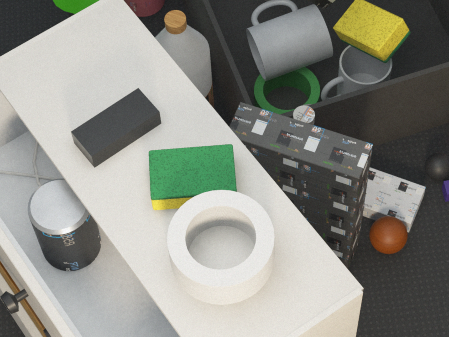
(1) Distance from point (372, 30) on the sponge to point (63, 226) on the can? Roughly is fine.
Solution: 67 centimetres or so.
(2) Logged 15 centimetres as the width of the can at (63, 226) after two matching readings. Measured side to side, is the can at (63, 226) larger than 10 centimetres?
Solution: Yes.
